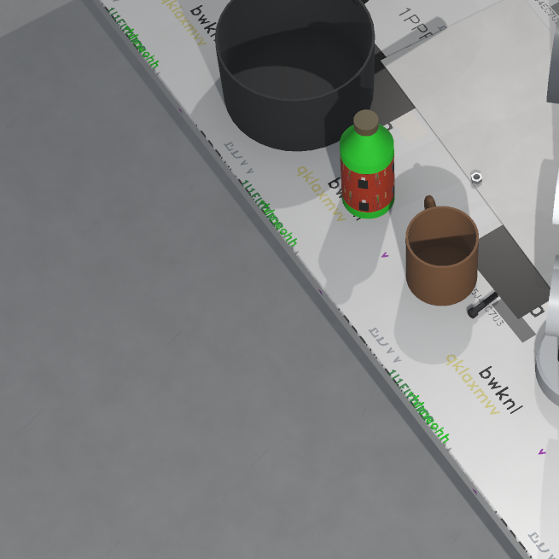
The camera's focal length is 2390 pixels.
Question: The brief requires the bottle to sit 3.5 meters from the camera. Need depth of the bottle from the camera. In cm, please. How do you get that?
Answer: Real span ≈ 6.4 cm
Edge pixels: (341, 164), (393, 163)
Apparent span = √((393 - 341)² + (164 - 163)²) = 52 px
Distance from the camera = focal length · real span / apparent span = 2390 · 6.4 / 52 = 294.2 cm
